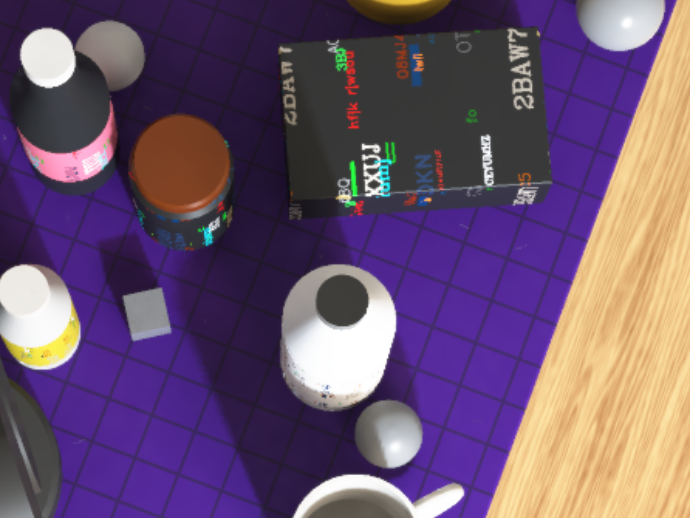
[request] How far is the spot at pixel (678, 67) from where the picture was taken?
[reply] 2.62 m
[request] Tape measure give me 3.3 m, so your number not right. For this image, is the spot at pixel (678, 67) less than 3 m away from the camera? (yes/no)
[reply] no
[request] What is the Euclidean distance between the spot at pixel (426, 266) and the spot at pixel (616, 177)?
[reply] 1.11 m
